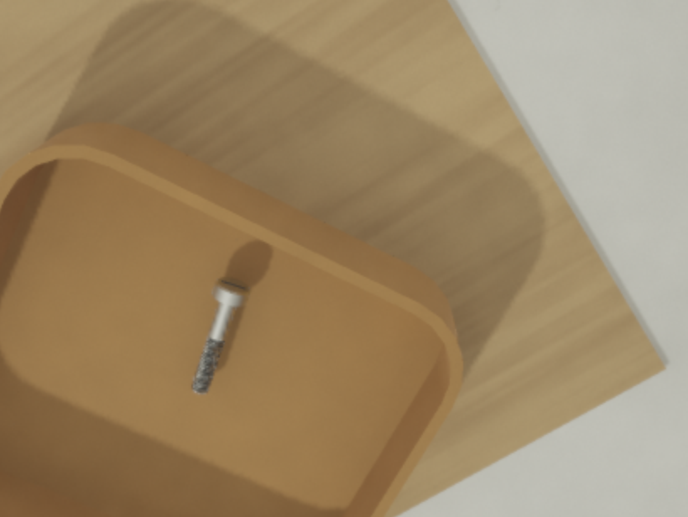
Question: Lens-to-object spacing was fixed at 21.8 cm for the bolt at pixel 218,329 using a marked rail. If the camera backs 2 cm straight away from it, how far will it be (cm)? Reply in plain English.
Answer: That comes to 23.8 cm.

